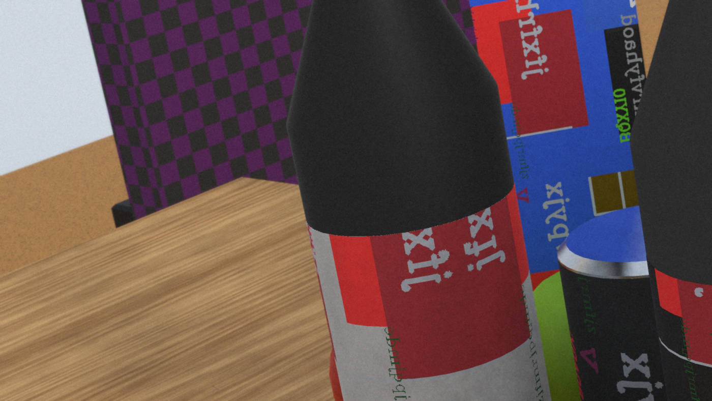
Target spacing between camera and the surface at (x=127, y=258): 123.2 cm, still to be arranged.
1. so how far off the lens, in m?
1.106 m.
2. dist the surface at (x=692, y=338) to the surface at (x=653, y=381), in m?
0.145 m.
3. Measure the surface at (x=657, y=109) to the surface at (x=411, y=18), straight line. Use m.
0.118 m.
